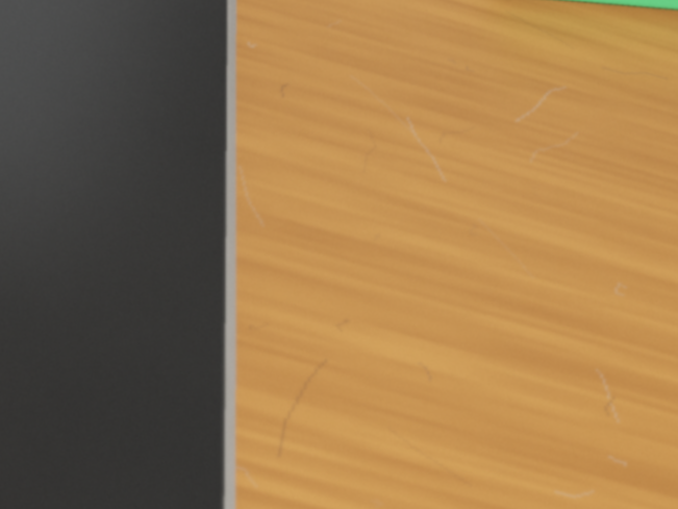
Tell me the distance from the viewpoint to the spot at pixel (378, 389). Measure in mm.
roughly 340 mm
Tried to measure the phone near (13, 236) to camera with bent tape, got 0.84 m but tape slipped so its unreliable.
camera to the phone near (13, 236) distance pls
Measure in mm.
roughly 331 mm
